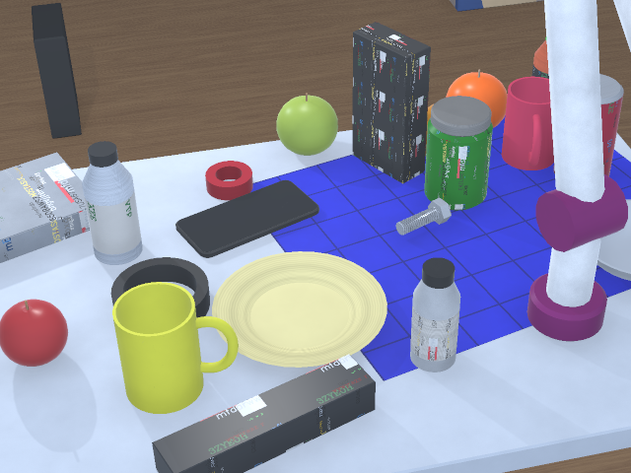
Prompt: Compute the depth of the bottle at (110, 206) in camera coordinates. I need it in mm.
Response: 1166 mm

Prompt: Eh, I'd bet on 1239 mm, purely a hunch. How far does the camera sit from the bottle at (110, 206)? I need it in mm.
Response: 1166 mm

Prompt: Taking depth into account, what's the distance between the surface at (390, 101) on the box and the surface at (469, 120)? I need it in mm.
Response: 105 mm

